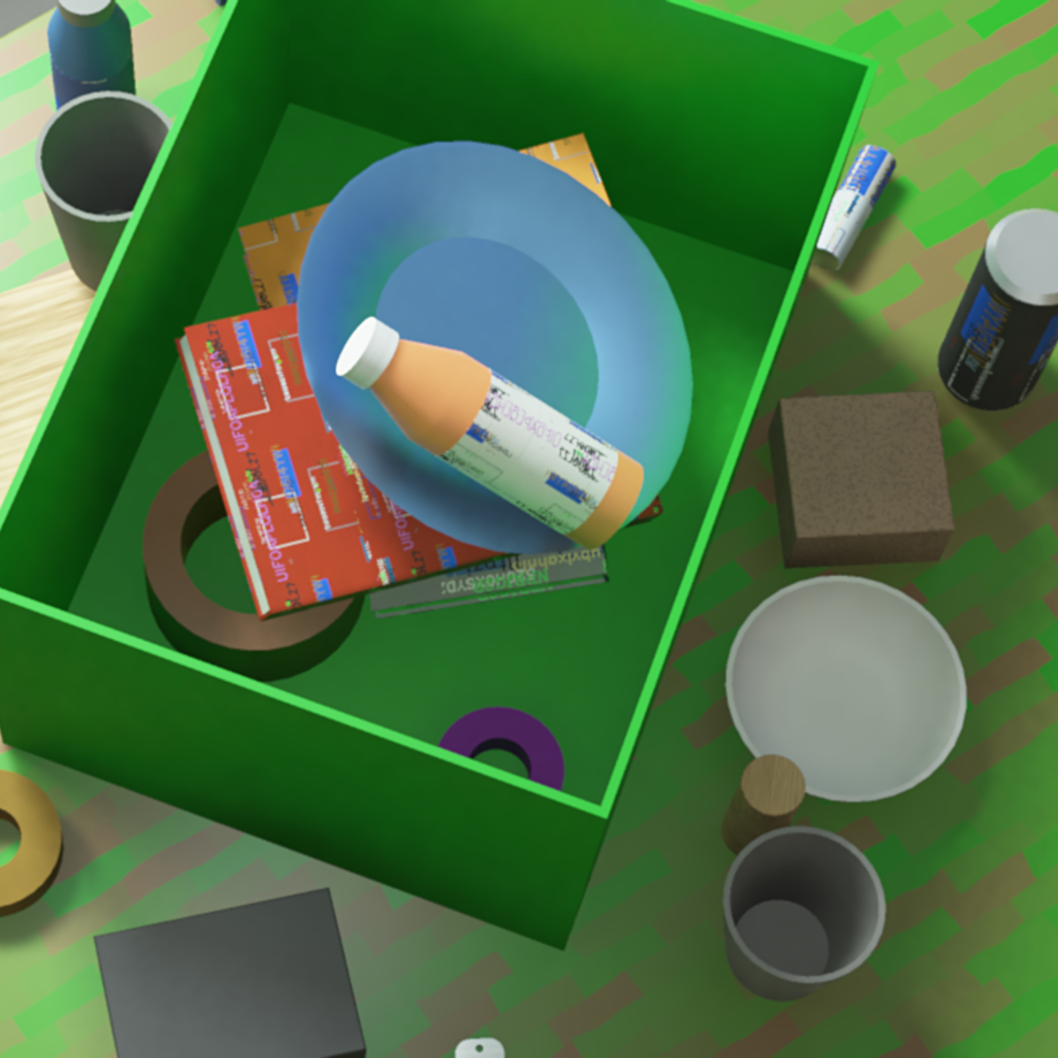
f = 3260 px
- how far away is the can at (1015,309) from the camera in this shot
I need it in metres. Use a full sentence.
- The depth of the can at (1015,309) is 1.6 m.
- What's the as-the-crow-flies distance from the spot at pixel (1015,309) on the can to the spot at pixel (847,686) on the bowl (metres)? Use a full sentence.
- The distance from the spot at pixel (1015,309) on the can to the spot at pixel (847,686) on the bowl is 0.21 m.
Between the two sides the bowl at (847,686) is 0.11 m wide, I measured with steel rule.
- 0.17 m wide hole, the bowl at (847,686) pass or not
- Yes
